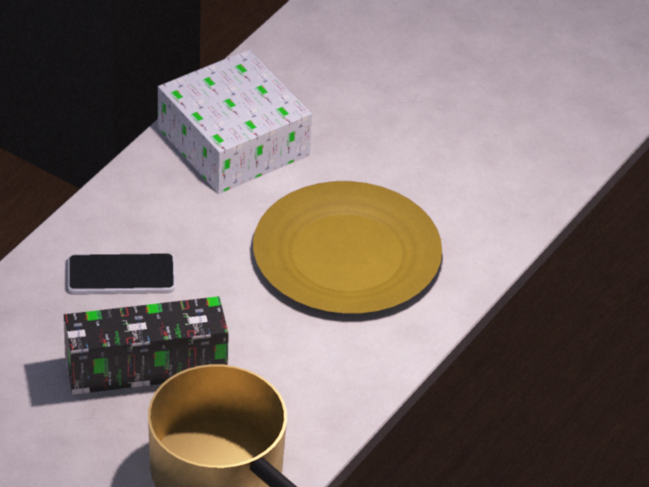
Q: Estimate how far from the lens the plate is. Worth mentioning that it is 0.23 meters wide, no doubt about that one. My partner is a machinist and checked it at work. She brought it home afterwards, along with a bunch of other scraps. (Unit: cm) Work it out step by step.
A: Real size = 23.0 cm (from the question)
Opposite edges: (253, 247), (441, 247)
Apparent size = 441 − 253 = 188 px
Focal length ≈ 2810 px
Depth = focal length × real size / apparent size = 2810 × 23.0 / 188 = 343.8 cm
